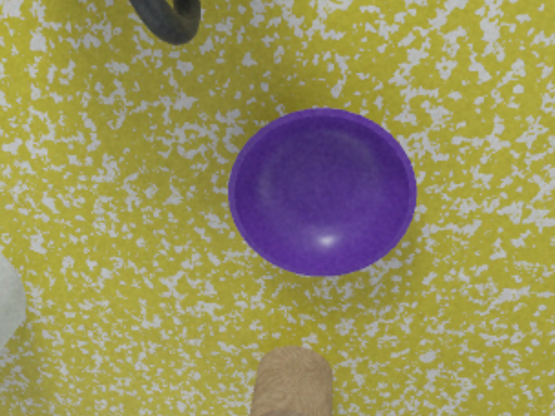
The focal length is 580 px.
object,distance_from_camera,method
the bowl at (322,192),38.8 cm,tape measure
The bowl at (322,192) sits 38.8 cm from the camera.
